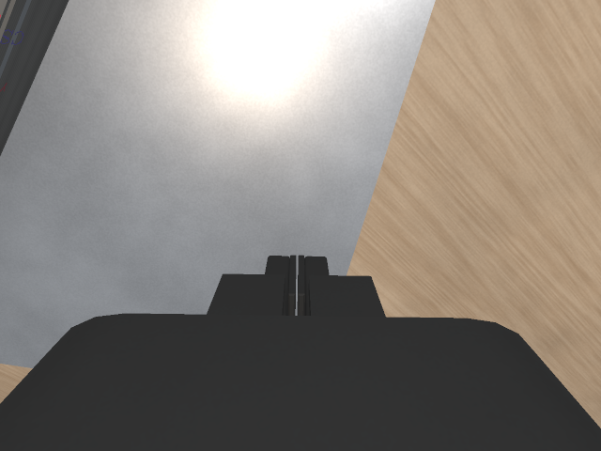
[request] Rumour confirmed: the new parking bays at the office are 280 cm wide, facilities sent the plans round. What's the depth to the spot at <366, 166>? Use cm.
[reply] 12.2
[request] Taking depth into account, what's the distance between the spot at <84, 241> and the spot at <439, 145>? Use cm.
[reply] 14.4
